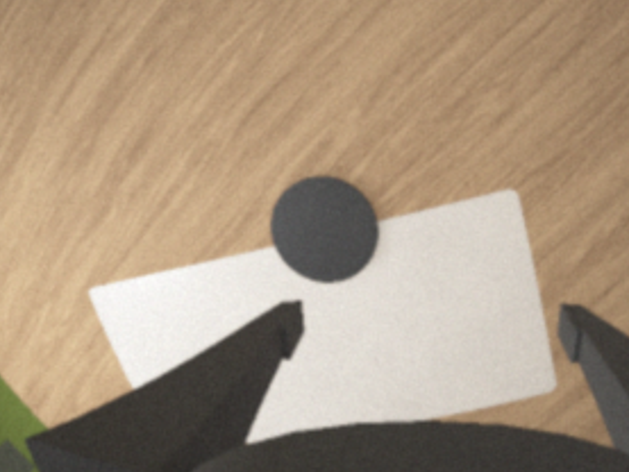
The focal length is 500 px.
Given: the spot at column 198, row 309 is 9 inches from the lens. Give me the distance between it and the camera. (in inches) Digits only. 9
